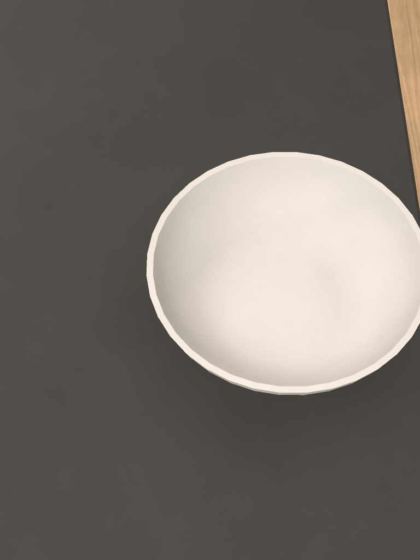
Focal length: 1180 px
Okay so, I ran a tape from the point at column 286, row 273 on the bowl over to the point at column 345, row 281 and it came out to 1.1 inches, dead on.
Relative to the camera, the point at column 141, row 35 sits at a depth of 25.2 inches.
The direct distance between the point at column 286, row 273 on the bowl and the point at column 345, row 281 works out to 1.1 inches.
